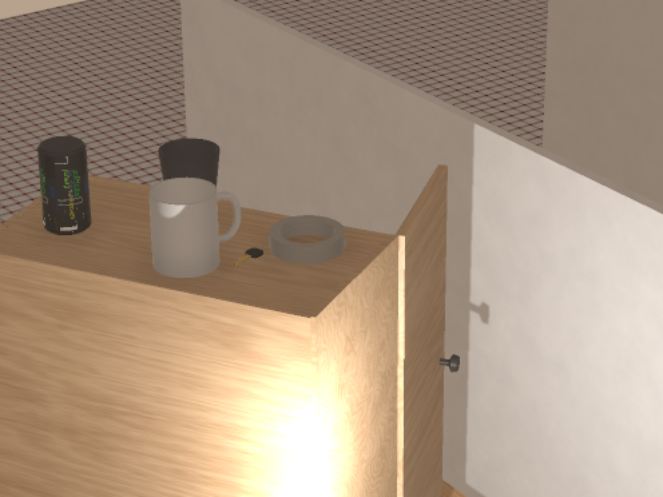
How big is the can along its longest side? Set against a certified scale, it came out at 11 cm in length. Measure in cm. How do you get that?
True span = 11.0 cm (as stated)
There's nothing to calculate: the length is 11.0 cm.
